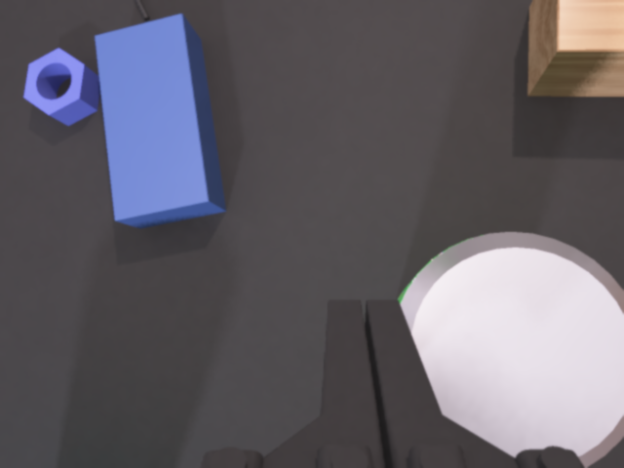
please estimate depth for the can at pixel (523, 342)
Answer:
10.8 cm
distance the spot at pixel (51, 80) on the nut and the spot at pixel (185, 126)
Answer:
9.6 cm
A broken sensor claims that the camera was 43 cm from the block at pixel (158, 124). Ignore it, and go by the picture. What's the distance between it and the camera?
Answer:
24.6 cm
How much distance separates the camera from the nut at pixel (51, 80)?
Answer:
28 cm
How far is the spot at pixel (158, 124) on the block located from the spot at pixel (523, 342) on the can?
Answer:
19.7 cm
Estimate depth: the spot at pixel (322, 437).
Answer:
7.1 cm
